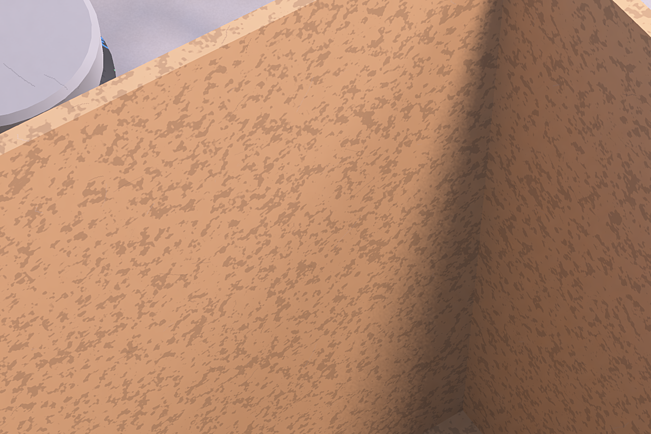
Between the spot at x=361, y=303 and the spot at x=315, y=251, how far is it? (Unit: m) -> approximately 0.04 m
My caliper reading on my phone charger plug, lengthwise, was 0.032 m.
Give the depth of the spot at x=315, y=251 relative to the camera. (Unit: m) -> approximately 0.5 m
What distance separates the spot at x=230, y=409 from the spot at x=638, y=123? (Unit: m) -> approximately 0.15 m
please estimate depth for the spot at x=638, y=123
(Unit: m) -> approximately 0.45 m
